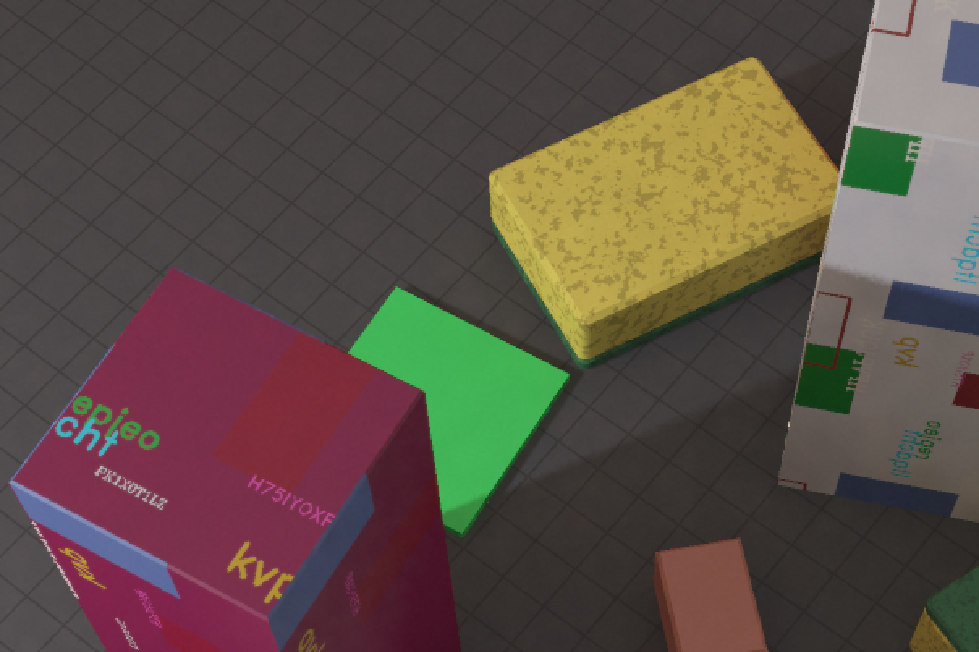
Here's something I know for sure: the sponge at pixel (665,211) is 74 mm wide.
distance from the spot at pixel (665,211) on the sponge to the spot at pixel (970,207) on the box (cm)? about 17.9 cm
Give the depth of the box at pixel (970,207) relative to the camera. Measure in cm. about 48.9 cm
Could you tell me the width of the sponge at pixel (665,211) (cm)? 7.4 cm
